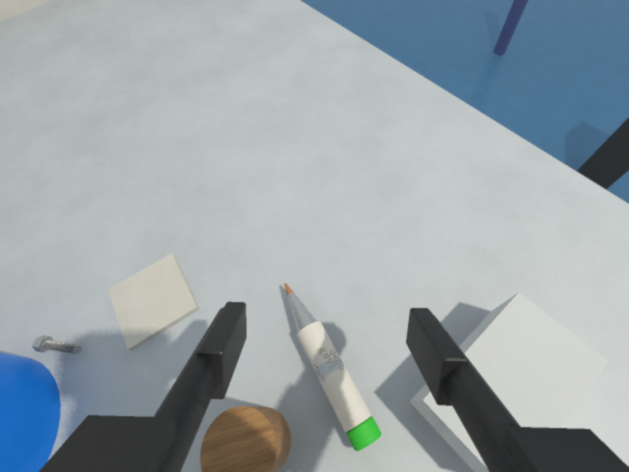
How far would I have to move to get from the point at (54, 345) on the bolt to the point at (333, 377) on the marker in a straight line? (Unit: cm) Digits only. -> 19.1
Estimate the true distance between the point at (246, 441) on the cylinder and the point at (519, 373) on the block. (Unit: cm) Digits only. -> 13.5
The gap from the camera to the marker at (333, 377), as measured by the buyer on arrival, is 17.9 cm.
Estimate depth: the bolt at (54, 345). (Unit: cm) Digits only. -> 21.4
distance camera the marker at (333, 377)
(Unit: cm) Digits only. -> 17.9
